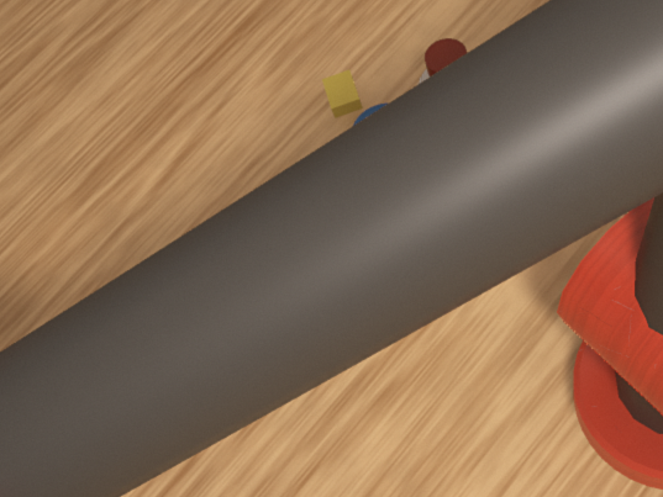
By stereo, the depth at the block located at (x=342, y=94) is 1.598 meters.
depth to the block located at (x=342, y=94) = 1.598 meters
